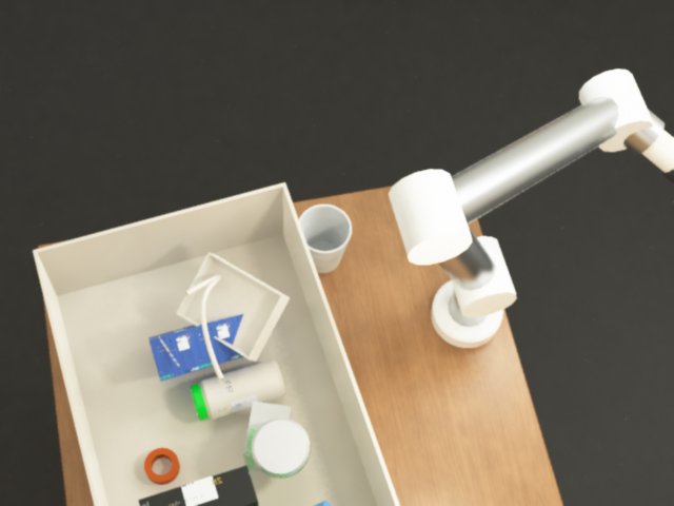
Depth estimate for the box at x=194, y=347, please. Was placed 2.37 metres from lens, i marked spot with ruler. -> 2.37 metres.
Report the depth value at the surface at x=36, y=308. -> 3.62 metres.
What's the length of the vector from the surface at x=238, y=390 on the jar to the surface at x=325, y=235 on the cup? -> 0.44 metres.
